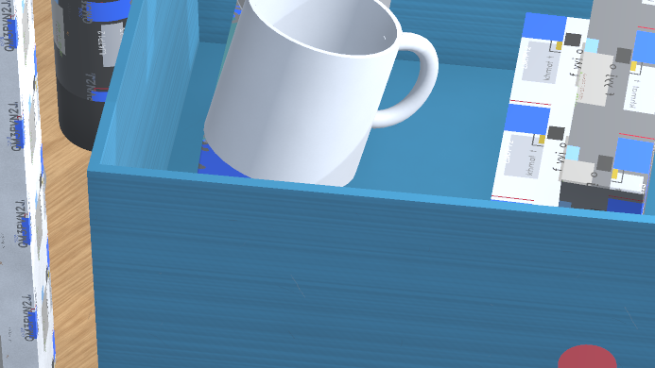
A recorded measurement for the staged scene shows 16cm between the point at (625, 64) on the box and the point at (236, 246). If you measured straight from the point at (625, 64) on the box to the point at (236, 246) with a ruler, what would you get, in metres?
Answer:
Straight line: 0.16 m.
